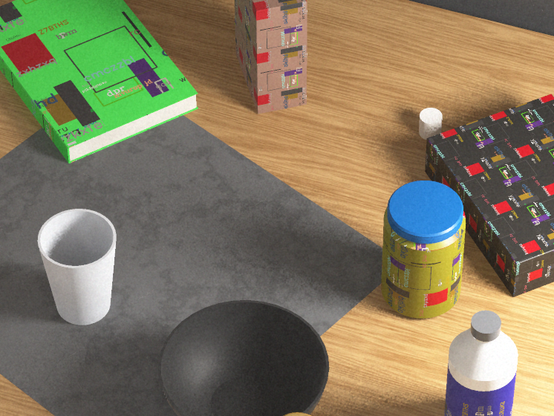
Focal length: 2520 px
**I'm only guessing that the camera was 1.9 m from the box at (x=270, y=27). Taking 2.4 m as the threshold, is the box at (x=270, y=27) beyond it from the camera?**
Yes.

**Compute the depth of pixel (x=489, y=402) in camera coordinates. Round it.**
2.5 m.

